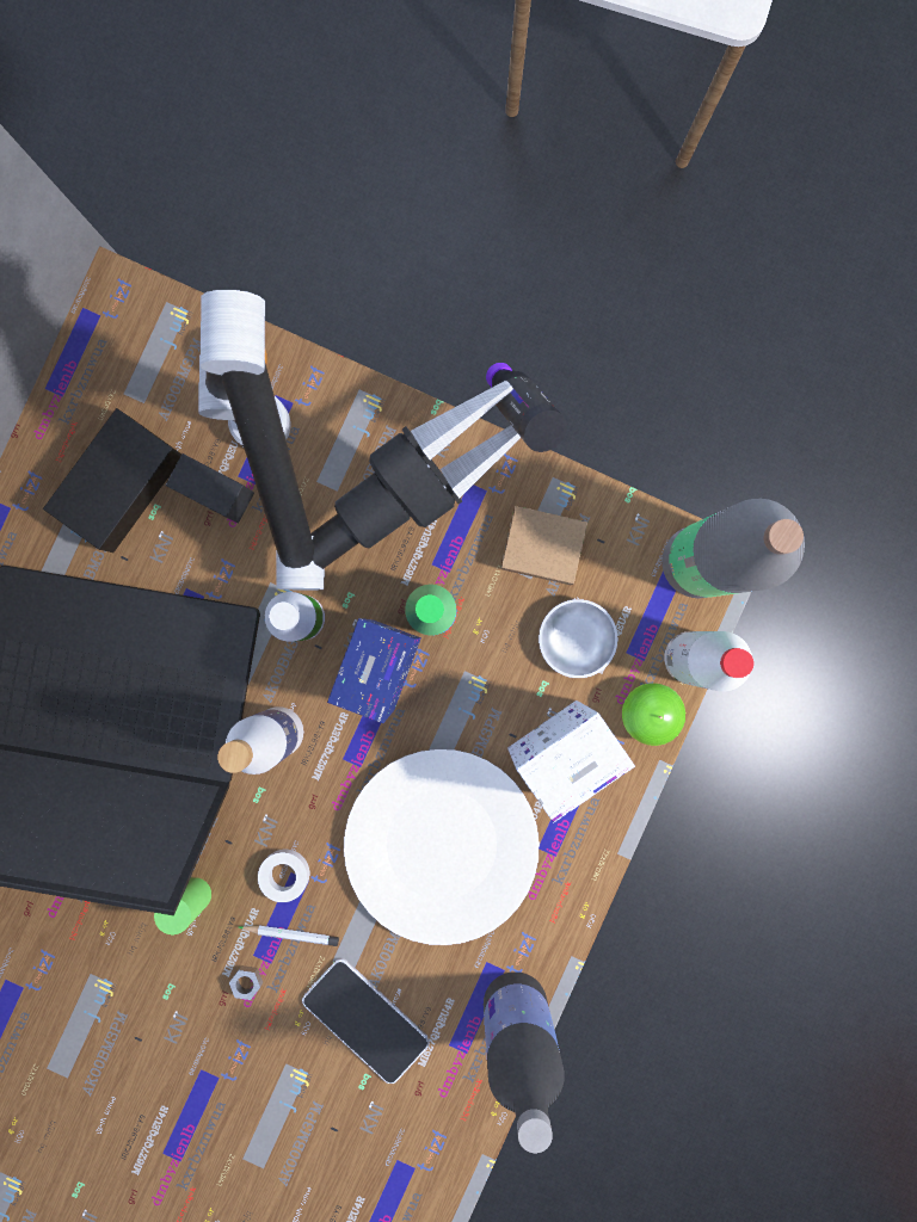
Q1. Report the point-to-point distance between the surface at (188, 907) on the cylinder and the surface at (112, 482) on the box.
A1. approximately 0.486 m

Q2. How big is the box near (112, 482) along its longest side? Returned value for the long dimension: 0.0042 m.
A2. Roughly 0.142 m. The 0.0042 m figure must have the wrong number or unit.

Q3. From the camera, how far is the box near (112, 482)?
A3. approximately 1.114 m

